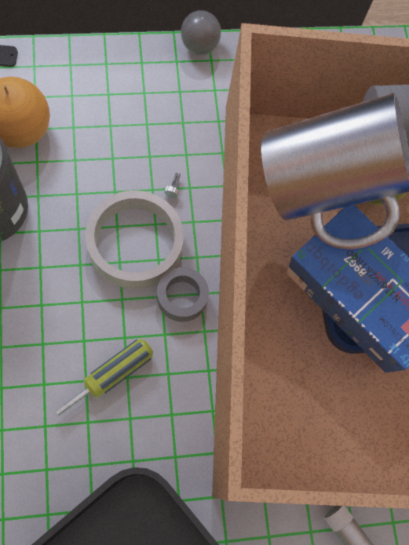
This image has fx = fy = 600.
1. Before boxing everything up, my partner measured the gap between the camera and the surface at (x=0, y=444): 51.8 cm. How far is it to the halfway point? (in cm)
25.9 cm
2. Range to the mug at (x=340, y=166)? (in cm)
Approx. 45.5 cm
